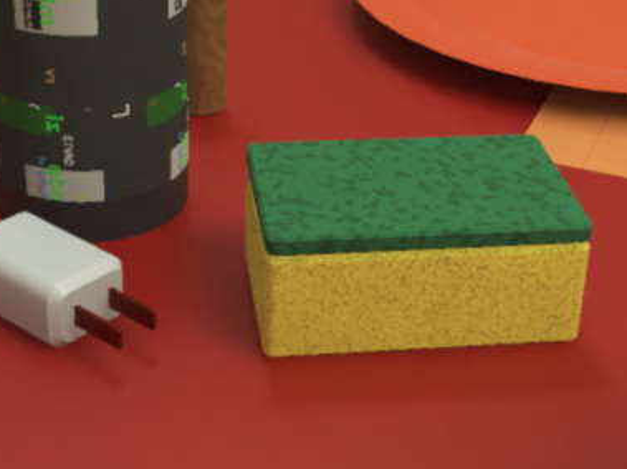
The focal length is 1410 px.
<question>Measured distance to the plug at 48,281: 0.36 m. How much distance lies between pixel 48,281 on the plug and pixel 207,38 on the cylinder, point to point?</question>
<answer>0.145 m</answer>
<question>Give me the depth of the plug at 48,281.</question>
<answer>0.36 m</answer>
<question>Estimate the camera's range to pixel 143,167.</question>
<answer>0.41 m</answer>
